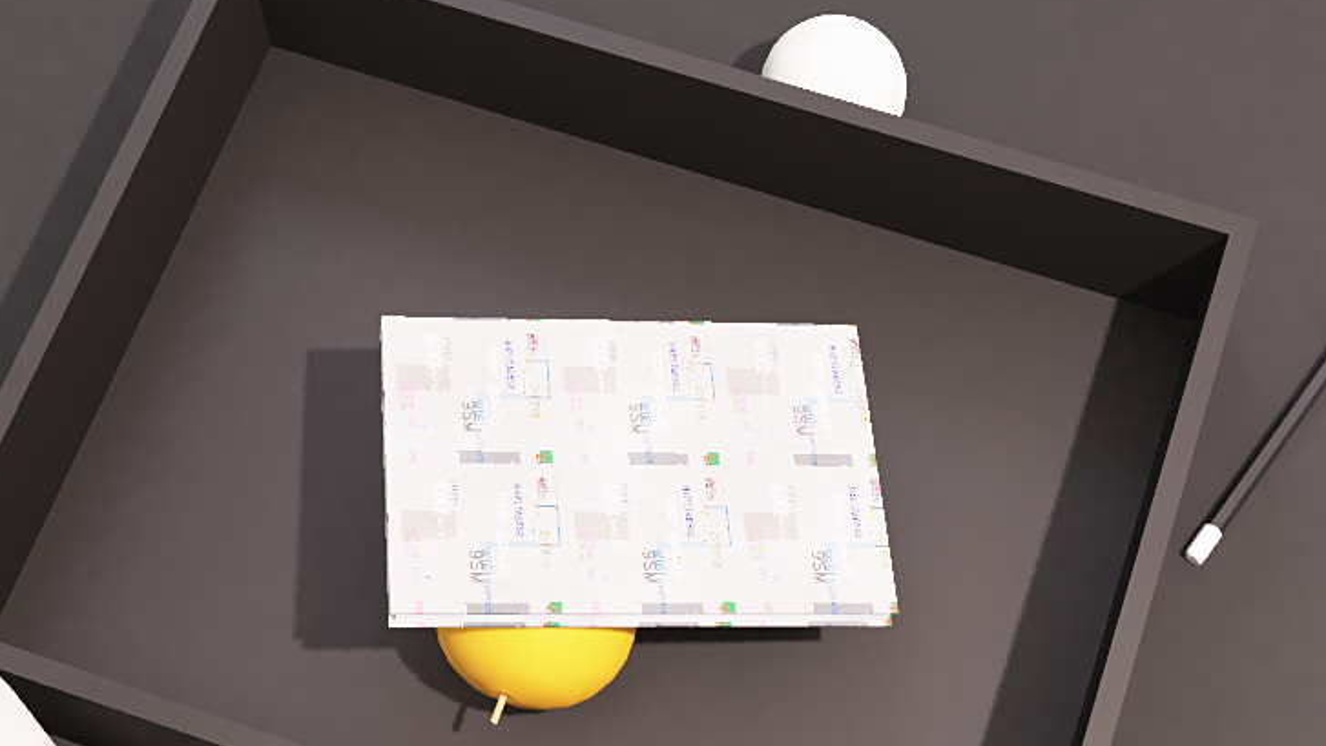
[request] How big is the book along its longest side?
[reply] ~6.7 inches.
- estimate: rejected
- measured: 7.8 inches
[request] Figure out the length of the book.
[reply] 7.8 inches.
